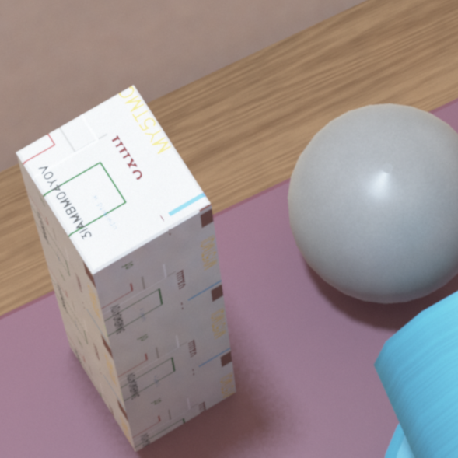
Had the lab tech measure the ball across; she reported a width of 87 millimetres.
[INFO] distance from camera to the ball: 1458 millimetres
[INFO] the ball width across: 87 millimetres
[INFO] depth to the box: 1295 millimetres
